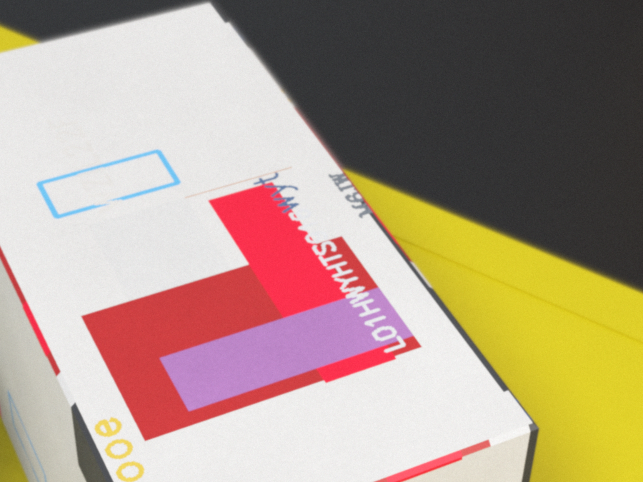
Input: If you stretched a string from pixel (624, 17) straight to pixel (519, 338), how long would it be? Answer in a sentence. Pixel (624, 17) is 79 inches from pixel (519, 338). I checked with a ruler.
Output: It comes to 79 inches.
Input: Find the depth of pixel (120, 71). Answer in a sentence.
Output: The depth is 10 inches.
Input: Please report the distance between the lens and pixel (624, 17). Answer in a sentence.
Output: It's 87 inches away.
